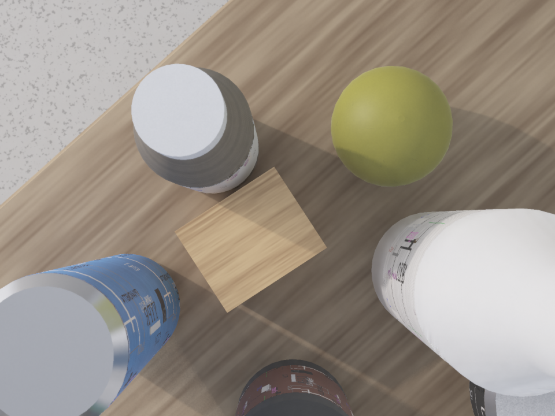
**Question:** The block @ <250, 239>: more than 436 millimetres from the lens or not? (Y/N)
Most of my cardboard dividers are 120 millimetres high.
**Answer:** N

